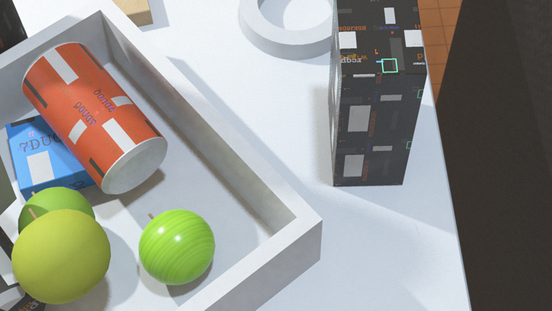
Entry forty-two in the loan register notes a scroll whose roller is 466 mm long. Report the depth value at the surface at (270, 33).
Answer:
800 mm
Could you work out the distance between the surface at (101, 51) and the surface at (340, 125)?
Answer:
266 mm
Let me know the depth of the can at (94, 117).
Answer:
667 mm
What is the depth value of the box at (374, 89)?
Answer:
615 mm
